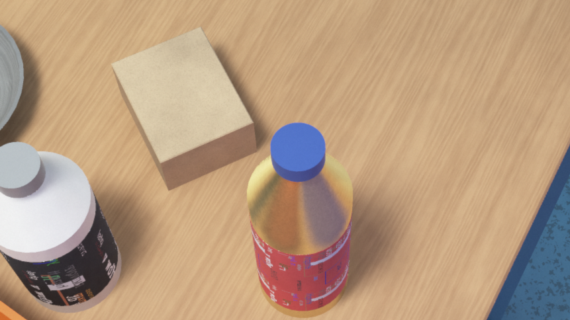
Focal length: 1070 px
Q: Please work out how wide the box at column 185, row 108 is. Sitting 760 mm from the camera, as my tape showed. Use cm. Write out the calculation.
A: Depth ≈ 76.0 cm (from the question)
Edges: (138, 130), (231, 84)
Size in pixels = √((231 − 138)² + (130 − 84)²) = 104 px
True size = depth × size in pixels / focal length = 76.0 × 104 / 1070 = 7.4 cm
